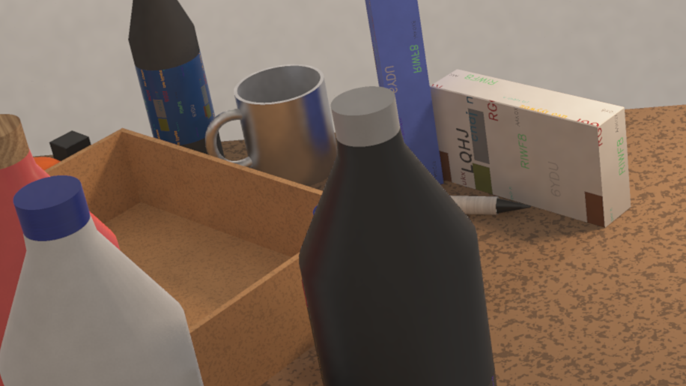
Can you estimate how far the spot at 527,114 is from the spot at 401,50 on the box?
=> around 12 cm
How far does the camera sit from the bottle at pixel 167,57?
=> around 122 cm
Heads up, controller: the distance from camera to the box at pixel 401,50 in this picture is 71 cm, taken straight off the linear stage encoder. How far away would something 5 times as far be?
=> 355 cm
